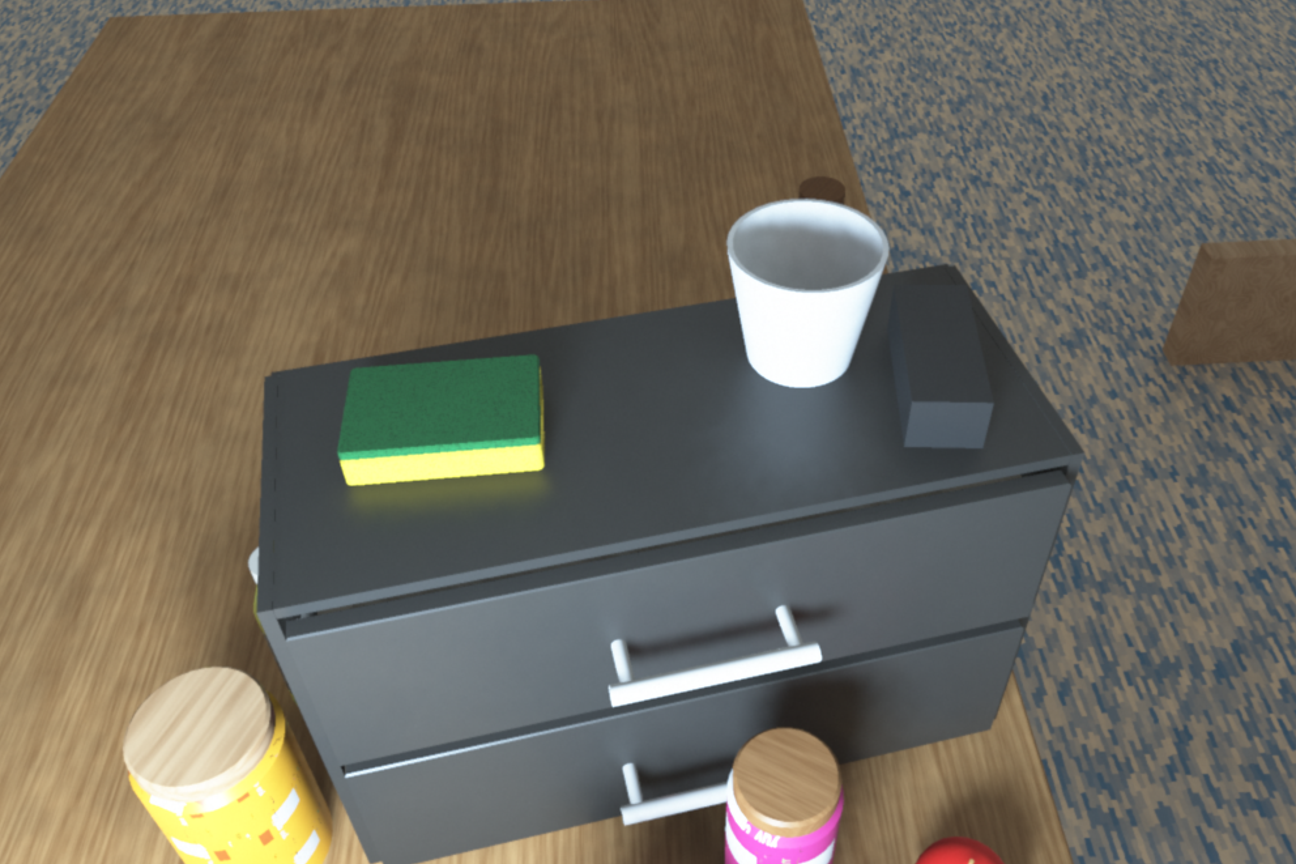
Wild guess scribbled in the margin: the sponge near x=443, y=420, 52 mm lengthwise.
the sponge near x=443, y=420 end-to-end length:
105 mm
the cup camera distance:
671 mm
